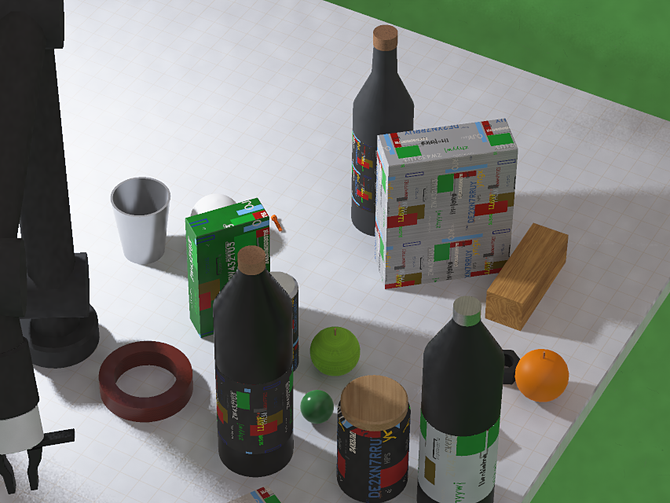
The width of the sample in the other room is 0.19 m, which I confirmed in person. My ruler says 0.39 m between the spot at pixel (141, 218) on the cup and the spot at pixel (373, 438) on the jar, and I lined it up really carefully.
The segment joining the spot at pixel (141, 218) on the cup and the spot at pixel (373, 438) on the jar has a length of 0.39 m.
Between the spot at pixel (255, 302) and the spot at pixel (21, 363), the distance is 0.27 m.
